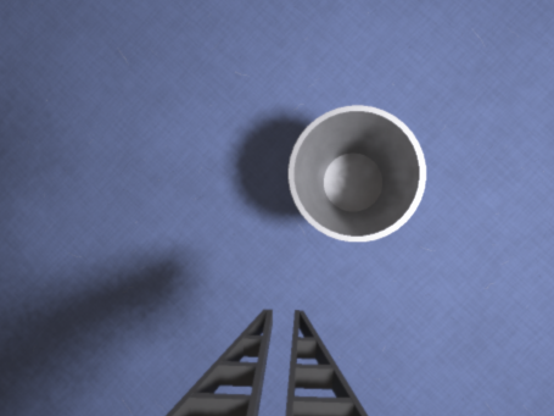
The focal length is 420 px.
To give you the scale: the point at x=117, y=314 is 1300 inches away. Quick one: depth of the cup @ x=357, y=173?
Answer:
~13.4 inches
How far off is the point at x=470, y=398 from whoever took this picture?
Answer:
~13.1 inches
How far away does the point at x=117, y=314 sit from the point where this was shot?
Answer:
1300 inches can't be right. It looks like about 15 inches.
